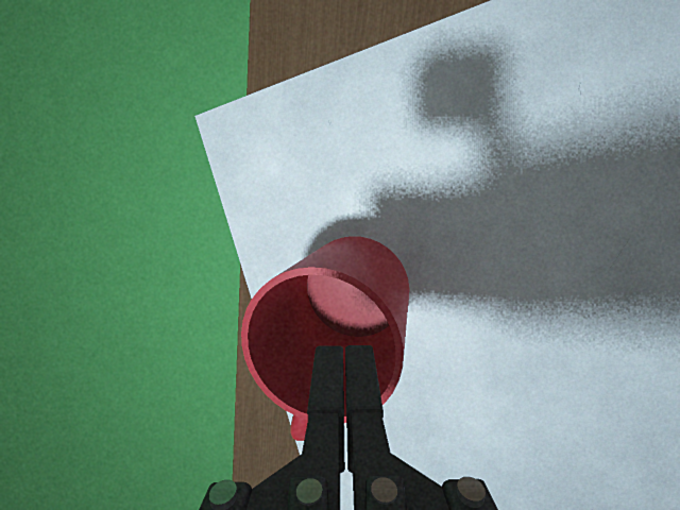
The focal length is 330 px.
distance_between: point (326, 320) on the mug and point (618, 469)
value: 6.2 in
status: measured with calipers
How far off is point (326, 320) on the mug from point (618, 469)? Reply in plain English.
6.2 in

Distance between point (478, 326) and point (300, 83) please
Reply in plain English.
It comes to 5.7 in.

